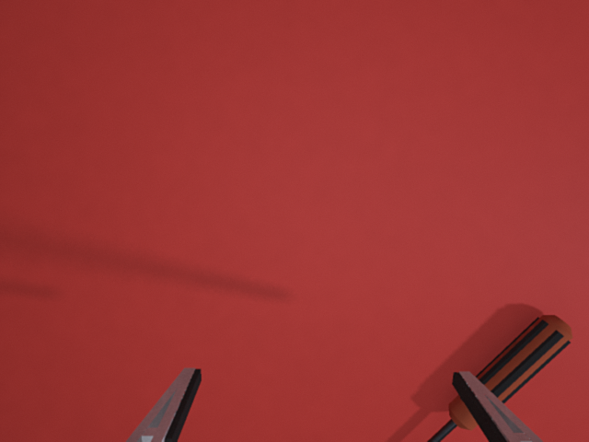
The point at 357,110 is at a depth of 14 cm.
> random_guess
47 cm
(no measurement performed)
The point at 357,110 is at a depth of 14 cm.
